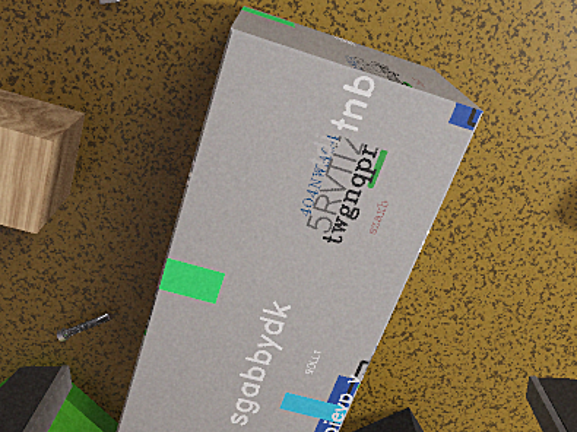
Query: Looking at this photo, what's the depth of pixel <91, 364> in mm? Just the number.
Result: 310
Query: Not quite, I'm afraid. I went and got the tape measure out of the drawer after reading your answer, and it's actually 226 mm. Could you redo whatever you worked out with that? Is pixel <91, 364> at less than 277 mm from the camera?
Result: Yes
